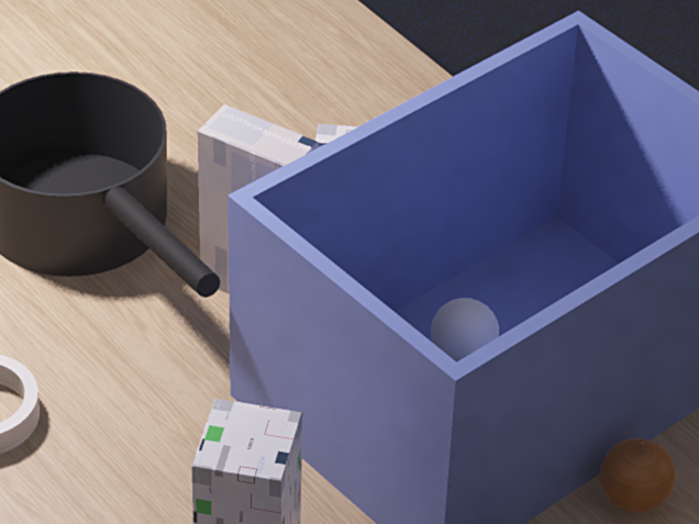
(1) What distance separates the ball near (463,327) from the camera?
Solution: Around 2 meters
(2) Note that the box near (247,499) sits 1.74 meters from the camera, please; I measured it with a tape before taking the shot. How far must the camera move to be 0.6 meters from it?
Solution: 1.14 meters
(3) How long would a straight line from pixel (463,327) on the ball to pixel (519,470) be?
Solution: Around 0.15 meters
